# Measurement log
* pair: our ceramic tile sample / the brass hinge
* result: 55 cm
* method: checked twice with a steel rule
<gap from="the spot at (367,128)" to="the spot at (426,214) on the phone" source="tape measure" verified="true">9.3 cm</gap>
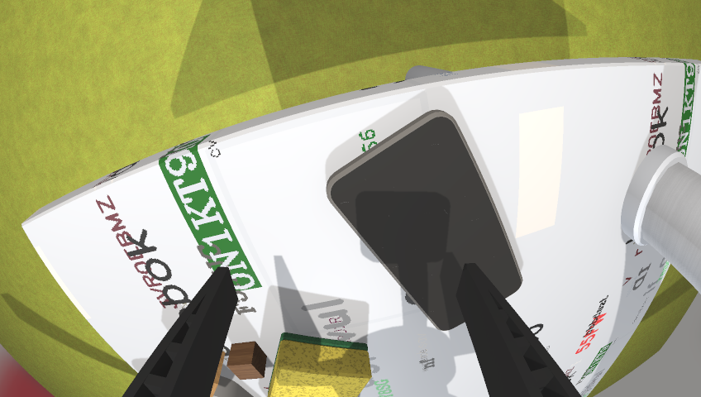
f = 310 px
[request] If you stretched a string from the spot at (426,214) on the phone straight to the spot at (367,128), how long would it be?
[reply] 9.3 cm.
